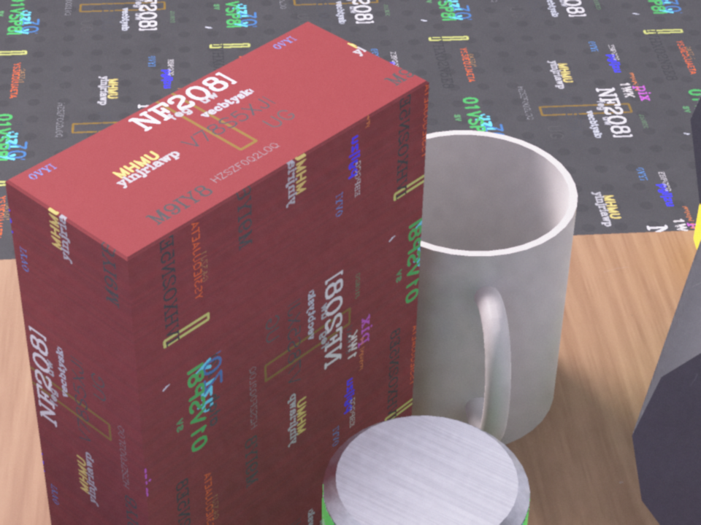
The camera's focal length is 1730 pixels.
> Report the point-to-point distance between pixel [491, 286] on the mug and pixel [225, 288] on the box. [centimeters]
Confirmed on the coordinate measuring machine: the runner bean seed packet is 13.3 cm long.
Around 14.6 cm
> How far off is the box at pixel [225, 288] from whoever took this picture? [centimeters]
Around 56.4 cm
